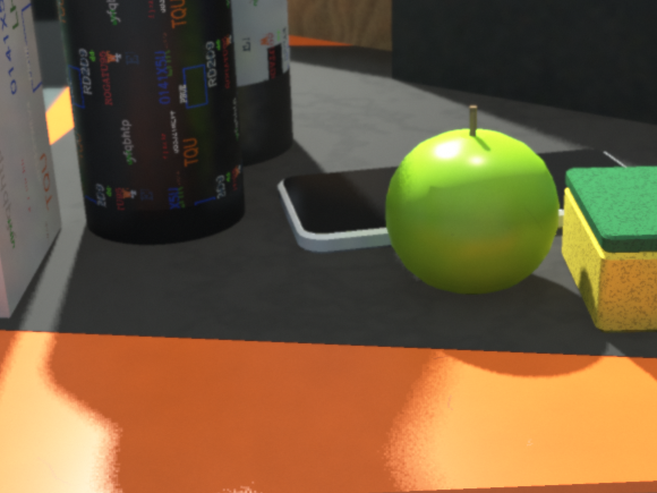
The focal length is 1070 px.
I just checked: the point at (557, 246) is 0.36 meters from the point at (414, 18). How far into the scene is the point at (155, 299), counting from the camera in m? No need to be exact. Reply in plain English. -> 0.52 meters.
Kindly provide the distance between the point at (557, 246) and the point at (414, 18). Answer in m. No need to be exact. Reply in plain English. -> 0.36 meters
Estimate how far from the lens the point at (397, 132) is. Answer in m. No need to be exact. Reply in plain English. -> That's 0.76 meters.
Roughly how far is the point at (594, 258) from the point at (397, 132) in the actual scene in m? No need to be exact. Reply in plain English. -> 0.31 meters
